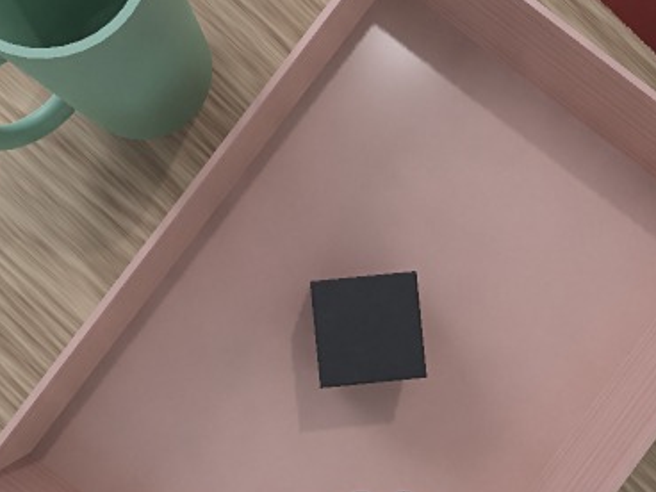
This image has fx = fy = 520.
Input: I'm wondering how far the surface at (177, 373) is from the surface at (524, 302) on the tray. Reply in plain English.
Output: The Euclidean distance from the surface at (524, 302) on the tray to the surface at (177, 373) measures 6.4 inches.
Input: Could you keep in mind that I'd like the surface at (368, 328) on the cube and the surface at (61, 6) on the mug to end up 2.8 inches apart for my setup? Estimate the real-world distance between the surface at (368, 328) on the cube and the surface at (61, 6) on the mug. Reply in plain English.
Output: A straight line from the surface at (368, 328) on the cube to the surface at (61, 6) on the mug would be 7.3 inches long.
